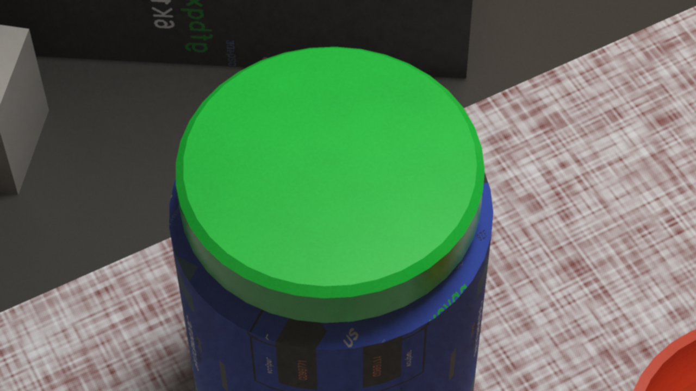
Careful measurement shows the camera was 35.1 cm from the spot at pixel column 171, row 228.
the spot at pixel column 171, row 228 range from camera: 35.1 cm
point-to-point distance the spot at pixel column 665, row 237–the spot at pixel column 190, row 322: 14.3 cm
